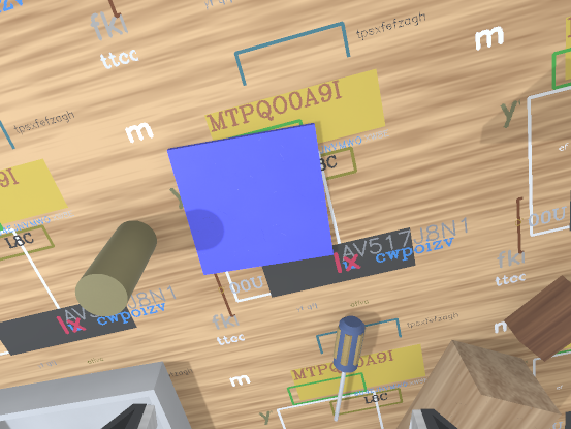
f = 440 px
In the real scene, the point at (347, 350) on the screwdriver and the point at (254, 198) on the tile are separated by 12.7 cm, point to point.
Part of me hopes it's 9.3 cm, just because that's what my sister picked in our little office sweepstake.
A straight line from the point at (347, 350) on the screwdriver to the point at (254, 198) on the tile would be 12.7 cm long.
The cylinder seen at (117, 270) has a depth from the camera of 23.2 cm.
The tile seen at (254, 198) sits 27.2 cm from the camera.
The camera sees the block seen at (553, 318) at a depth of 29.3 cm.
